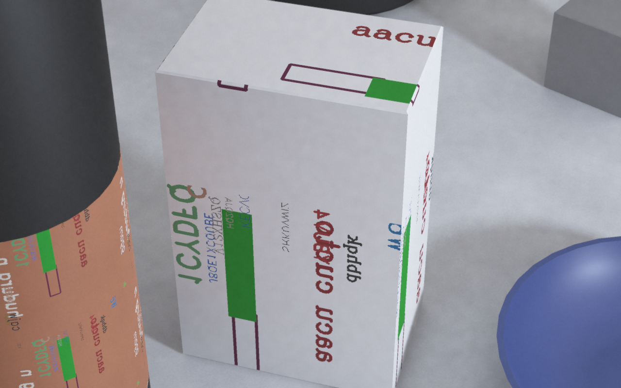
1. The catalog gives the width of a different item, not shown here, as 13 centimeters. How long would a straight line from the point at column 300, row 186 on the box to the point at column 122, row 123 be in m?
About 0.254 metres.
